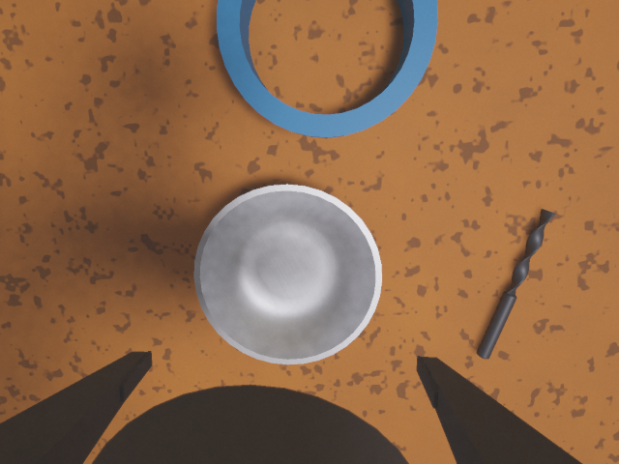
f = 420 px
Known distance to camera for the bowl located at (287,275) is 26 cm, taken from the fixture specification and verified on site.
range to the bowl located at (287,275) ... 26 cm
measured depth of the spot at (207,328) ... 27.4 cm
